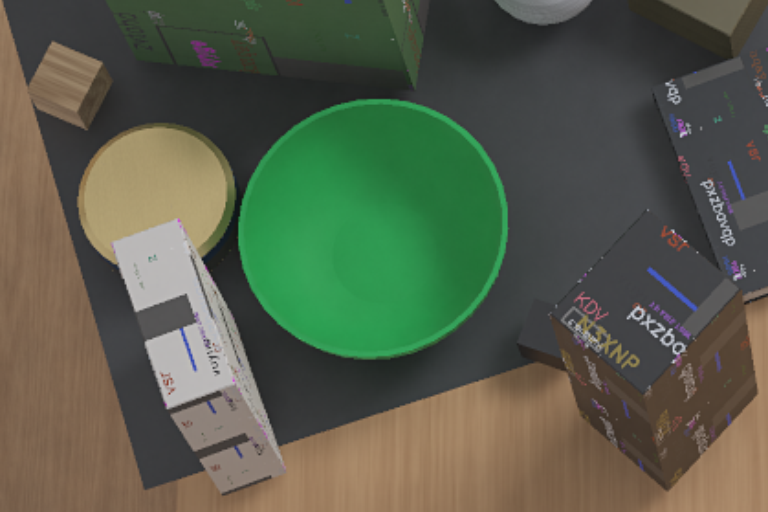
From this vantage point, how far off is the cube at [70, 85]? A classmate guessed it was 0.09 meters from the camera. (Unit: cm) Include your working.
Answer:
Physical span ≈ 3.7 cm
Edges: (39, 70), (101, 101)
Apparent span = sqrt((101 - 39)^2 + (101 - 70)^2) = 69 px
Focal length ≈ 4420 px
Depth = focal length * physical span / apparent span = 4420 * 3.7 / 69 = 237.0 cm
